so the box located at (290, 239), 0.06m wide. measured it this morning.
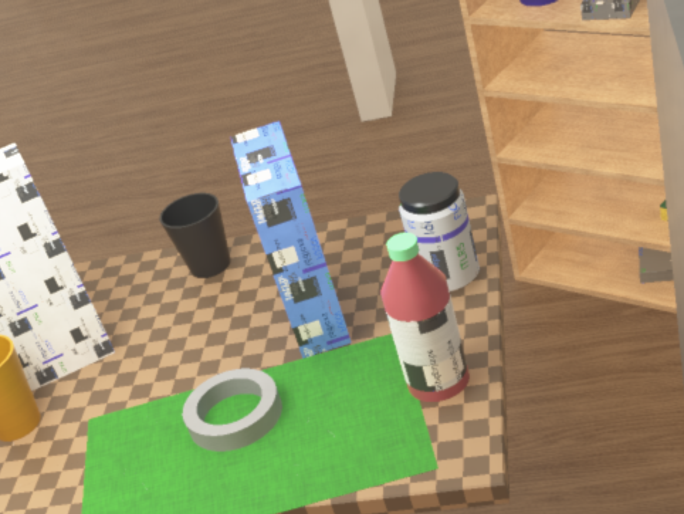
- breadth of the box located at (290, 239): 0.06m
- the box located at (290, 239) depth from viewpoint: 1.3m
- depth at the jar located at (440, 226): 1.37m
